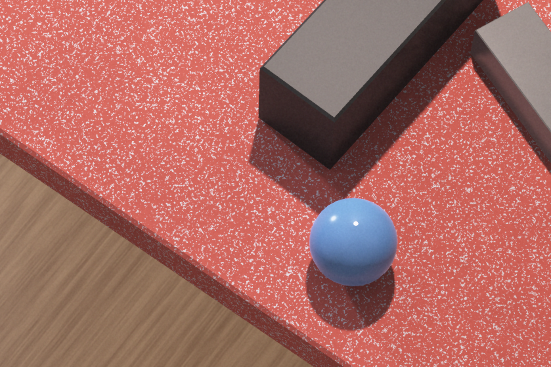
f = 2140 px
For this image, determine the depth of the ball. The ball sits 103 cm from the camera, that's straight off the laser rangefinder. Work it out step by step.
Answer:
Distance from the camera ≈ 103.0 cm, as given
So the depth is 103.0 cm.
